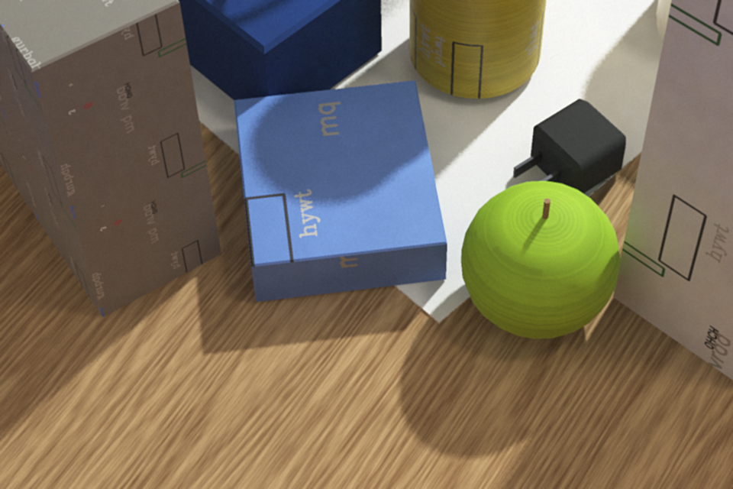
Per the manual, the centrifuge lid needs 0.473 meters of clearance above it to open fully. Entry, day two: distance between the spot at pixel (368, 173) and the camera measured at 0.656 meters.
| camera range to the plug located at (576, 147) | 0.666 meters |
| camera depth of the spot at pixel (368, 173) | 0.656 meters |
